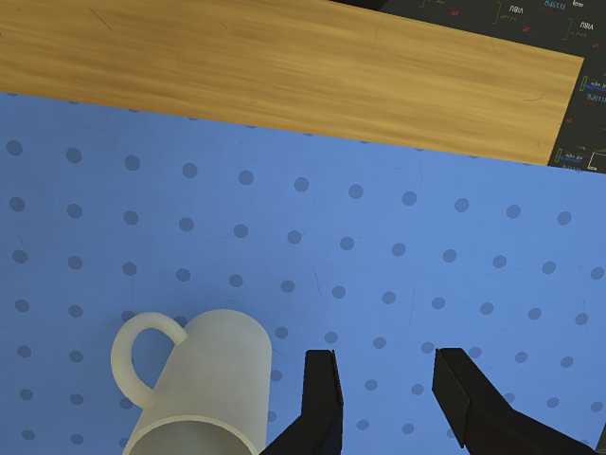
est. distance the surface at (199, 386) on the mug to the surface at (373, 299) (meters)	0.14
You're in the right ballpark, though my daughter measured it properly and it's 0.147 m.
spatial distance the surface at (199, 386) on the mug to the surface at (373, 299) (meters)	0.147
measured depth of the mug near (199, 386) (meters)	0.23
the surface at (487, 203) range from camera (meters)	0.303
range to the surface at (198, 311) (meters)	0.319
